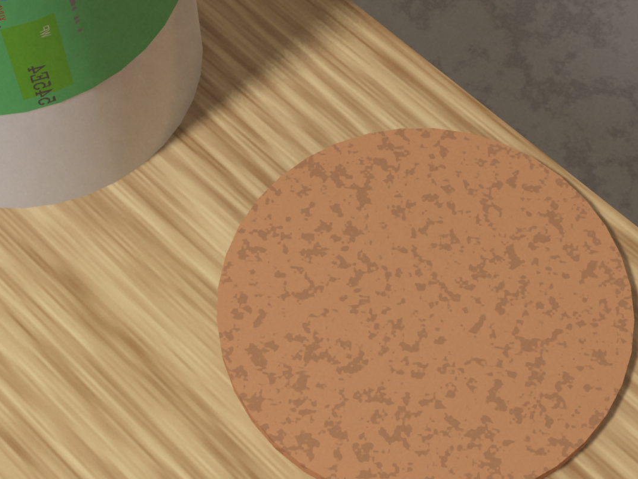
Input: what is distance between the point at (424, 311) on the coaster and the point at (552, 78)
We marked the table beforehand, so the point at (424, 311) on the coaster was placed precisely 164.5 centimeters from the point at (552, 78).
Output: 164.5 centimeters.
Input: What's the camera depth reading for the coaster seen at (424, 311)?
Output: Roughly 45.5 centimeters.
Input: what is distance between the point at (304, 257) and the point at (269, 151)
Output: Roughly 4.6 centimeters.
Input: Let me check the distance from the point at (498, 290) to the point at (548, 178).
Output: Roughly 4.5 centimeters.
